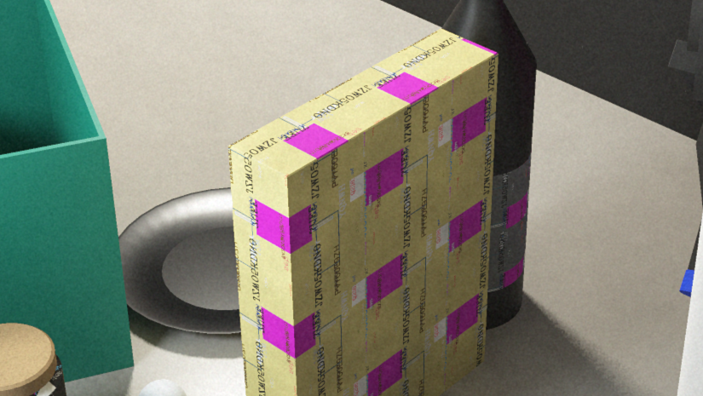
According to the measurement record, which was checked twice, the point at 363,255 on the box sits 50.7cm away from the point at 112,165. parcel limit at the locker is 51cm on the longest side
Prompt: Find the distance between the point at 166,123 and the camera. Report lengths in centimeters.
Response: 159.7cm

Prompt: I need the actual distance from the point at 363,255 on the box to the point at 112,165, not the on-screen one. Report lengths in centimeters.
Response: 50.7cm

